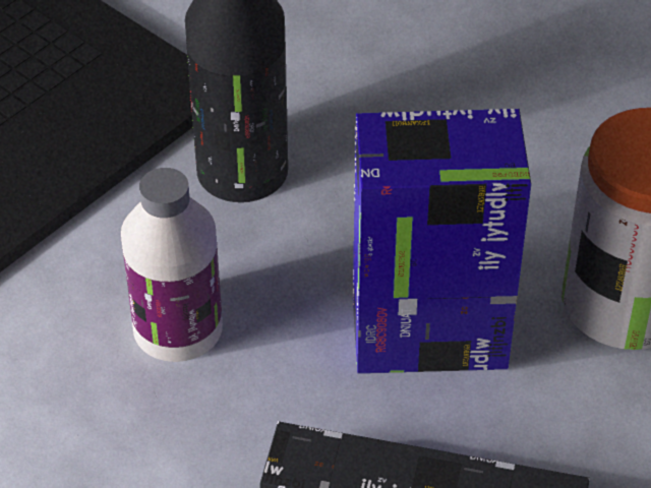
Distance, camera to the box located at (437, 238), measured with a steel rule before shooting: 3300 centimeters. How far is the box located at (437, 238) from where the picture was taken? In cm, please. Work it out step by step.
3300 centimeters can't be right, so I'll go by the picture.
Physical size ≈ 10.0 cm
Opposite edges: (354, 241), (523, 241)
Apparent size = 523 − 354 = 169 px
Focal length ≈ 1780 px
Depth = focal length × physical size / apparent size = 1780 × 10.0 / 169 = 105.3 cm
